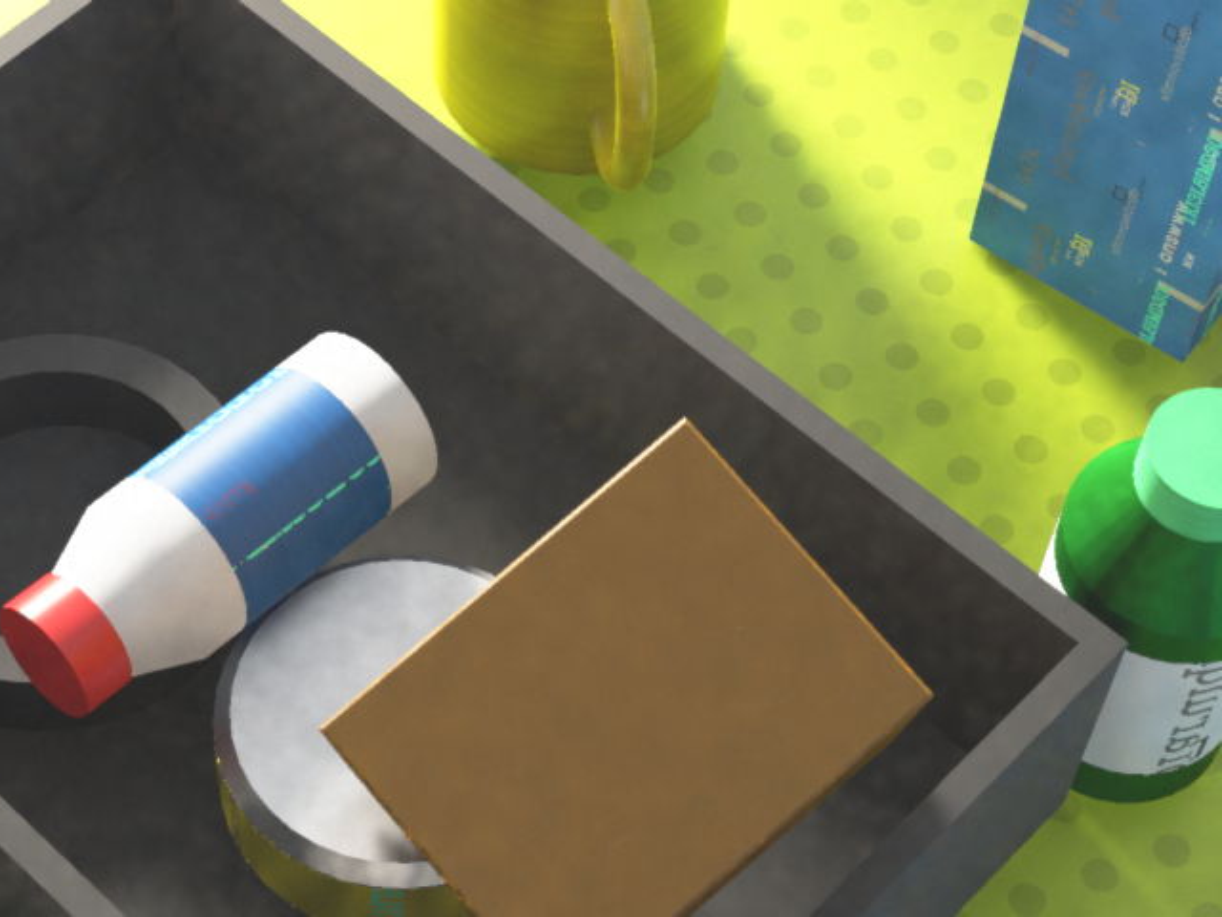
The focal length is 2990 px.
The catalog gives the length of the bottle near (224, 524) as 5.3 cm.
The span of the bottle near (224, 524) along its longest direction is 5.3 cm.
